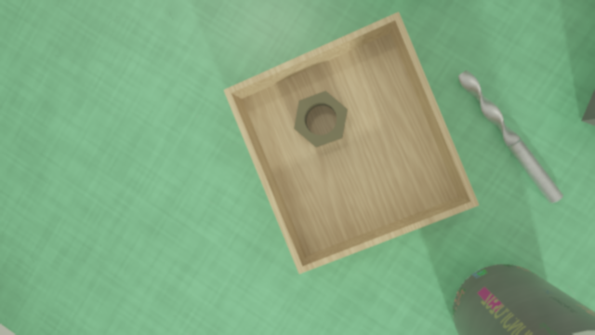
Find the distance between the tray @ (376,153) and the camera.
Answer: Approximately 11.5 inches.
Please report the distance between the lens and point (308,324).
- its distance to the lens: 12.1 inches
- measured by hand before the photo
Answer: The answer is 12.1 inches.
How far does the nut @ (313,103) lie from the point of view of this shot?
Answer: 11.1 inches from the camera.
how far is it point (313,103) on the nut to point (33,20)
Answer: I get 8.8 inches.
